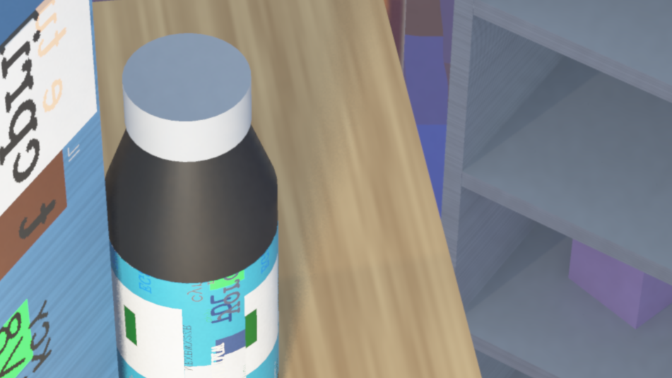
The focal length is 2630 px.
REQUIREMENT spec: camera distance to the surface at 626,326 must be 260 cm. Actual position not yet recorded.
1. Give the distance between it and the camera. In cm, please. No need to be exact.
208 cm.
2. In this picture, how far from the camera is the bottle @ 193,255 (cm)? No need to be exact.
About 63 cm from the camera.
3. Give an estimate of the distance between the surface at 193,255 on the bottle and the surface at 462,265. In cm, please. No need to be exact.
I'd say 142 cm.
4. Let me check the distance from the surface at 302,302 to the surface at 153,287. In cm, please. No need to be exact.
~9 cm
